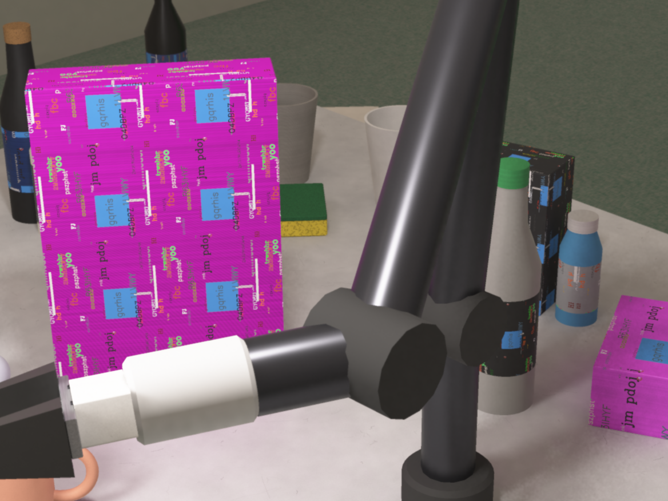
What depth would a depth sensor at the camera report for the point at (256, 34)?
It's about 5238 millimetres away.

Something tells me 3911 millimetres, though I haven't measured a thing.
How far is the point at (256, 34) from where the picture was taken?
Its depth is about 5238 millimetres.

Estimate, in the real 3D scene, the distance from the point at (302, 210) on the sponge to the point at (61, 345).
Estimated: 446 millimetres.

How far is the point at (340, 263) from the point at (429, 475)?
~464 millimetres

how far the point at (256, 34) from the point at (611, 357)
It comes to 4163 millimetres.

